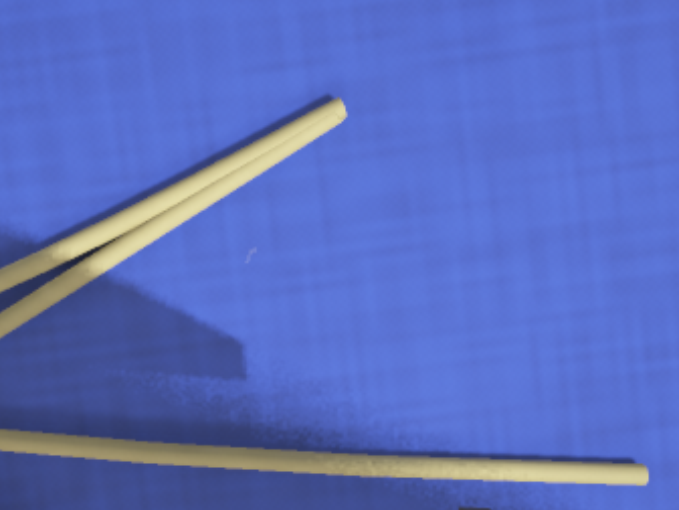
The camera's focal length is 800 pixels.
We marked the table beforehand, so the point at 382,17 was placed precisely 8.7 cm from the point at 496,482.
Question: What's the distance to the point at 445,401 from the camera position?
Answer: 15 cm

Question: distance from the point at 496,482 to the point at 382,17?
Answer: 8.7 cm

